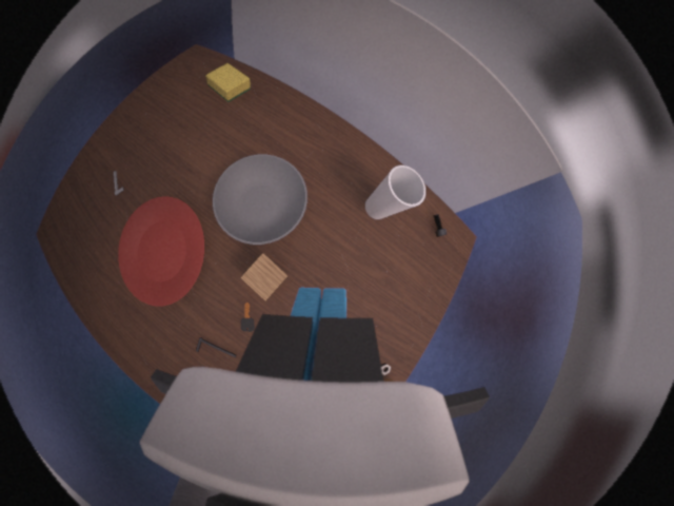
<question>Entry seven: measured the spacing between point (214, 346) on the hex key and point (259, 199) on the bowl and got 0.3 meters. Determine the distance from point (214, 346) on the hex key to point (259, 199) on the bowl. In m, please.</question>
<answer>0.3</answer>
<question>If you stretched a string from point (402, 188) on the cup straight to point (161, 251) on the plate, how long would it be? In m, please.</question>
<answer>0.499</answer>
